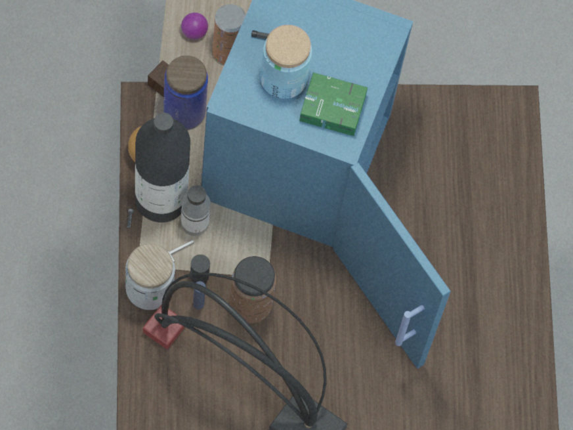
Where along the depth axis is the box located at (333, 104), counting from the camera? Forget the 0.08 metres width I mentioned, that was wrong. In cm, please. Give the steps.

Actual span ≈ 8.7 cm
Endpoints: (305, 96), (360, 111)
Span in the image = √((360 − 305)² + (111 − 96)²) = 57 px
Focal length ≈ 2360 px
Depth = focal length × actual span ÷ span in the image = 2360 × 8.7 ÷ 57 = 360.2 cm
